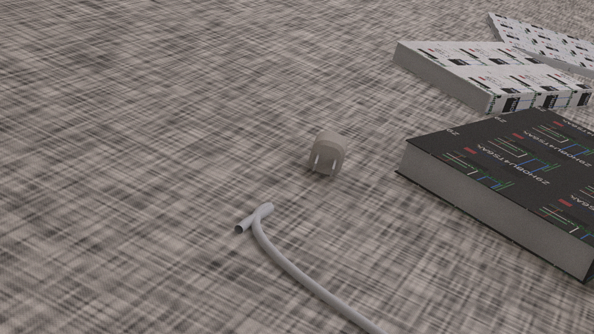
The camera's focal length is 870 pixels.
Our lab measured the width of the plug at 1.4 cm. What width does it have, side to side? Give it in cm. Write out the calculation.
Actual size ≈ 1.4 cm (given)
Answer: 1.4 cm
